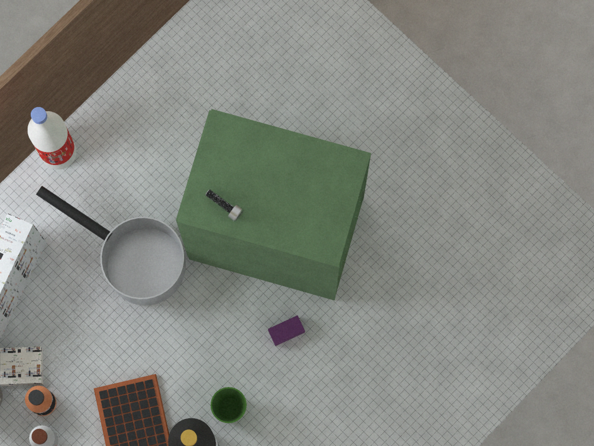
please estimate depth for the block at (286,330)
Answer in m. 3.69
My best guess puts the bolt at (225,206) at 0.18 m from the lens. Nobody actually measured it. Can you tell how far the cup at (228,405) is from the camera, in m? 3.69
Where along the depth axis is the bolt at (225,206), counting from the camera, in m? 3.36
